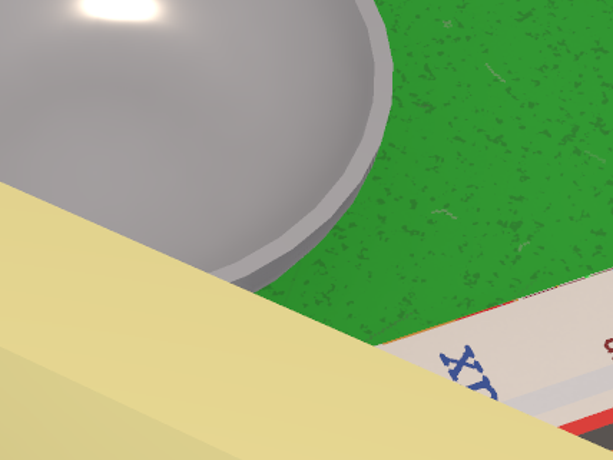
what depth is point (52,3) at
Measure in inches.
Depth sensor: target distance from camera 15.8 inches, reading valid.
Using the given value, 15.8 inches.
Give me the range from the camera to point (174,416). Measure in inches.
6 inches.
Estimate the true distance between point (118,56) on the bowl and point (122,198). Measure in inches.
1.3 inches
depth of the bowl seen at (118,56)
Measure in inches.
Depth: 15.7 inches.
